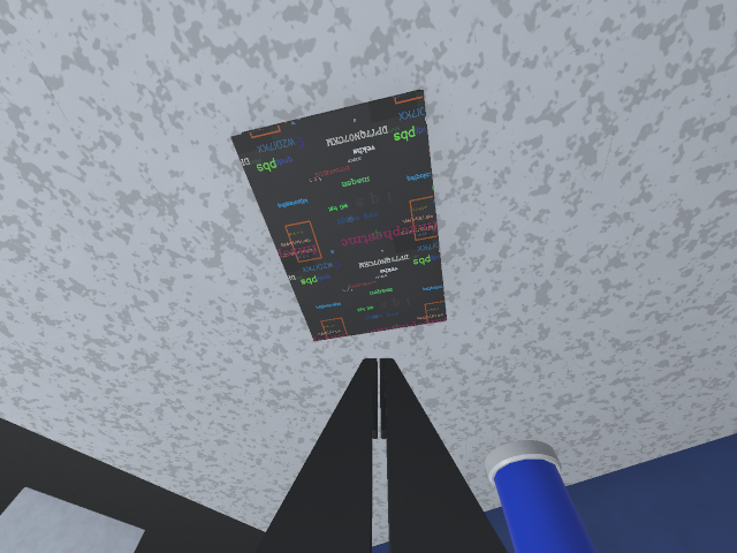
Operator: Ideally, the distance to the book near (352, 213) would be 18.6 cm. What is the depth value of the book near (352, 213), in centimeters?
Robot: about 21.7 cm
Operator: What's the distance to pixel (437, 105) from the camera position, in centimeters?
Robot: about 19.8 cm
